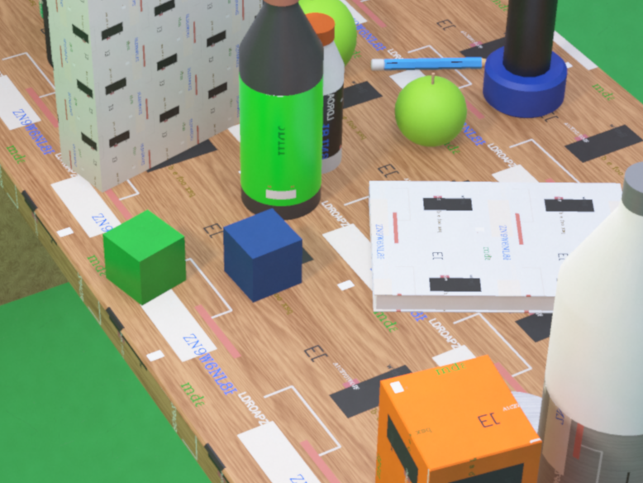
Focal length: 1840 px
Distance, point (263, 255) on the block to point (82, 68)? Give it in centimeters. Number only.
20.9
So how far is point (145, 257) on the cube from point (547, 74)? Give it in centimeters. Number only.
41.3
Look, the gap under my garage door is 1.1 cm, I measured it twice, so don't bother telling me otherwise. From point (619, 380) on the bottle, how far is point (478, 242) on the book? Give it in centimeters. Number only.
38.6
